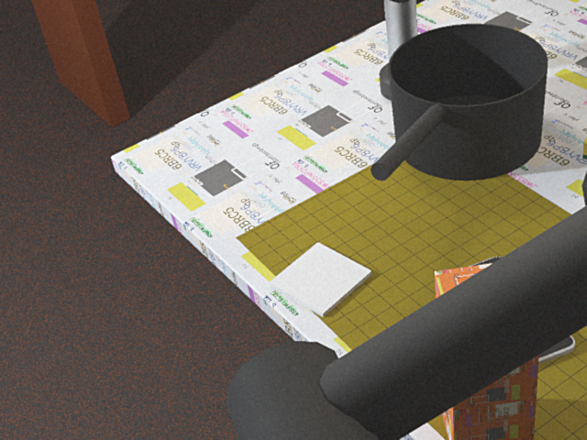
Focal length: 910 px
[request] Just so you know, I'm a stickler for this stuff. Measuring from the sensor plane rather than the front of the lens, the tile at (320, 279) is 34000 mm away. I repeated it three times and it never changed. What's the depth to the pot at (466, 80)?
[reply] About 1276 mm
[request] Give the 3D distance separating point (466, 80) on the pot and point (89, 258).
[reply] About 1268 mm
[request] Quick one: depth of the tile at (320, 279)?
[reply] It looks closer to 1043 mm, so I'd double-check that 34000 mm.
